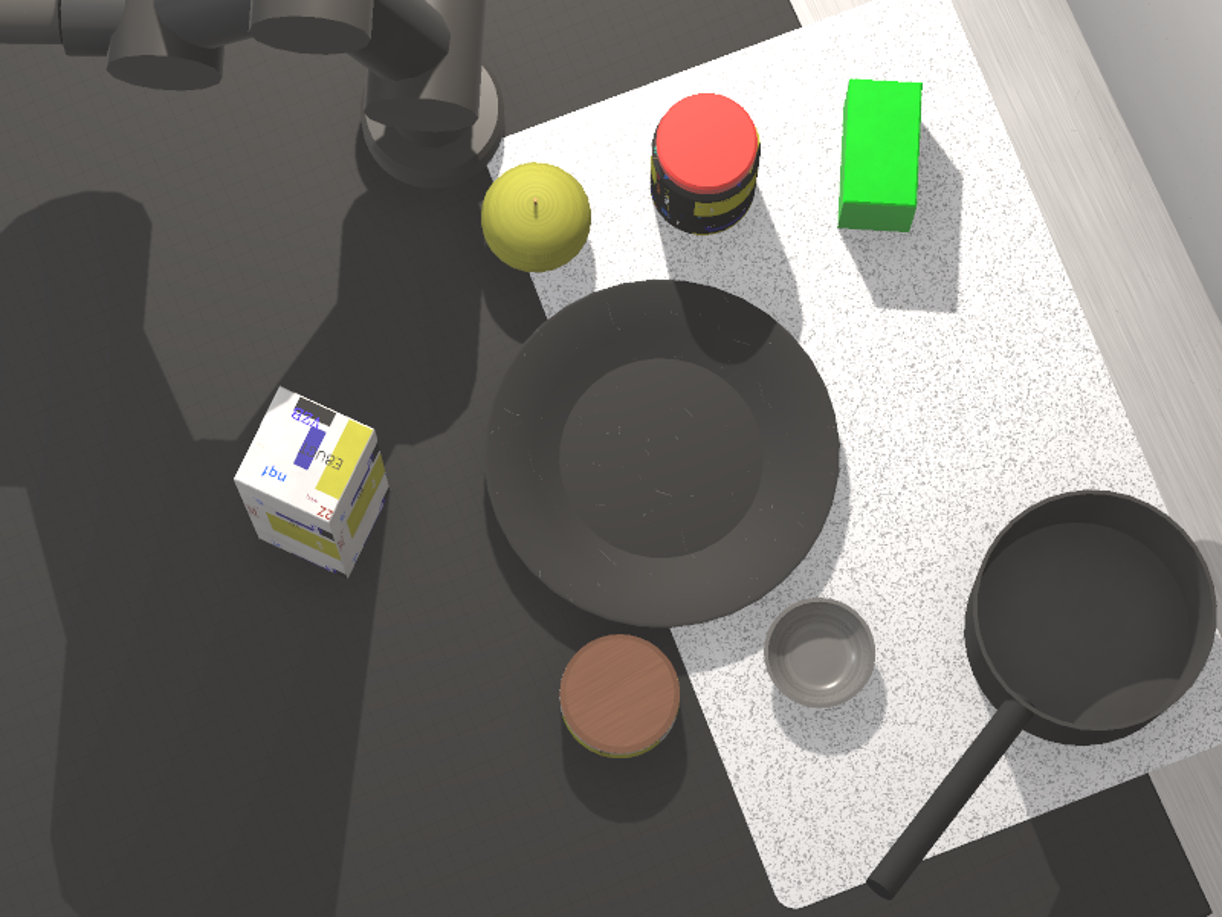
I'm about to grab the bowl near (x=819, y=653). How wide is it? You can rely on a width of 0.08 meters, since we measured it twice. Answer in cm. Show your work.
Real size ≈ 8.0 cm, as given
Answer: 8.0 cm
